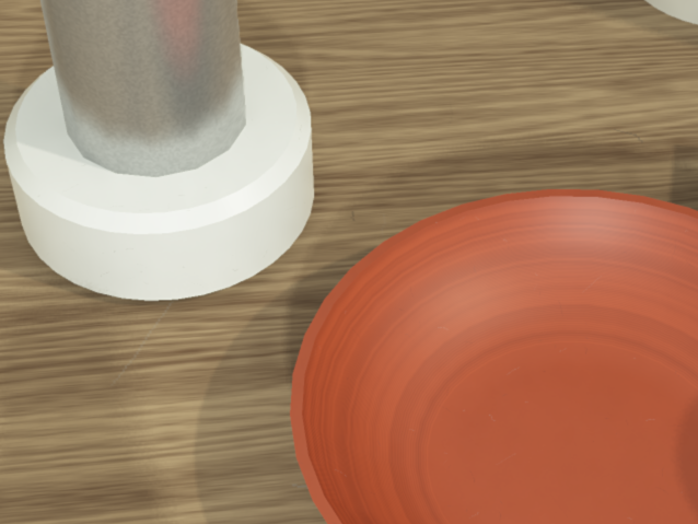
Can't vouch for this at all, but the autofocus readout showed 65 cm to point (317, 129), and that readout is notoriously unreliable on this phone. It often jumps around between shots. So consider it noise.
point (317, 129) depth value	50 cm
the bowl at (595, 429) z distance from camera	41 cm
